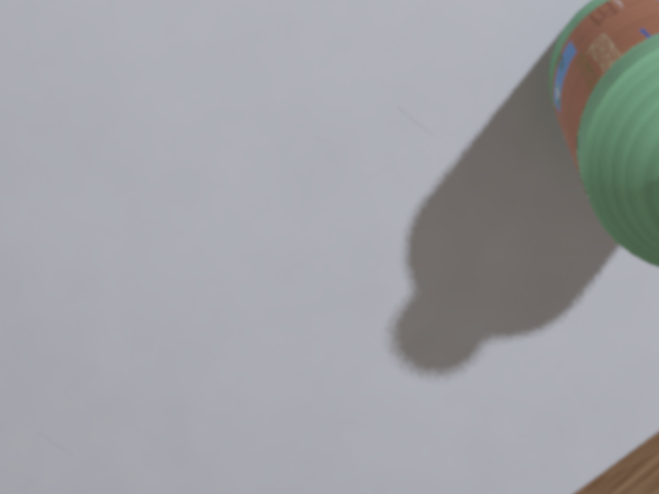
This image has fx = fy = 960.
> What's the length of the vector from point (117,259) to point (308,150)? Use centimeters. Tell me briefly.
That's roughly 8.4 centimetres.
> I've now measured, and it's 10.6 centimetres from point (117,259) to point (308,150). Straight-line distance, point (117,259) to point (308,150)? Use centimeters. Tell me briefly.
No need to estimate: it's 10.6 centimetres.
